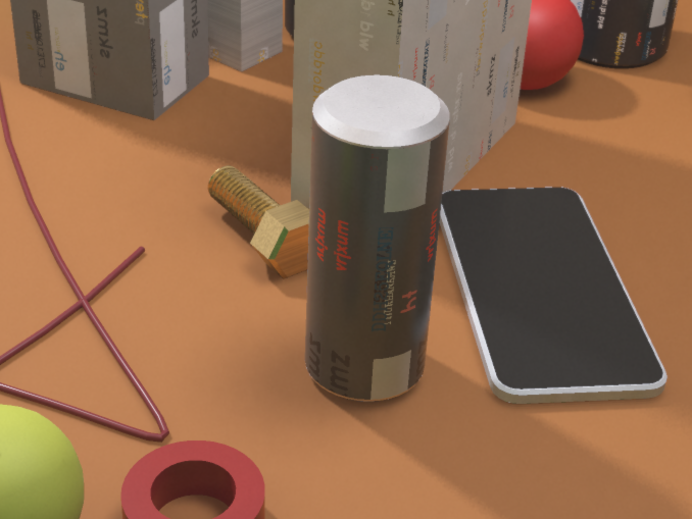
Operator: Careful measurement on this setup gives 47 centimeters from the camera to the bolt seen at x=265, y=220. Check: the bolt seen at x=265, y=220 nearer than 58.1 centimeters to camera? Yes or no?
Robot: yes
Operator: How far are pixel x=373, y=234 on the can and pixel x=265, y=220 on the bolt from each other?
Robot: 9.7 centimeters
